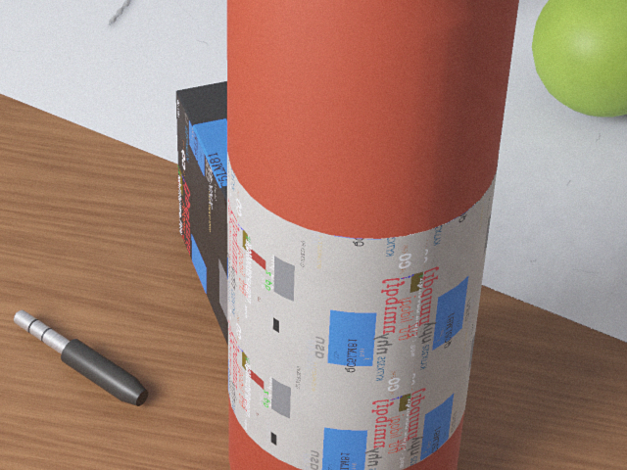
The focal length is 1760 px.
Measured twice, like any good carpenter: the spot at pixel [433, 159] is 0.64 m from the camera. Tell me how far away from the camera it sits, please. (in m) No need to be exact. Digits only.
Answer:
0.64
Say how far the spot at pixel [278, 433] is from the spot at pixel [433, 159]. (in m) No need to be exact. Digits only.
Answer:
0.17
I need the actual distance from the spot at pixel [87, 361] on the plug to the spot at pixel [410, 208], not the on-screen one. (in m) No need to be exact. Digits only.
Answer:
0.25
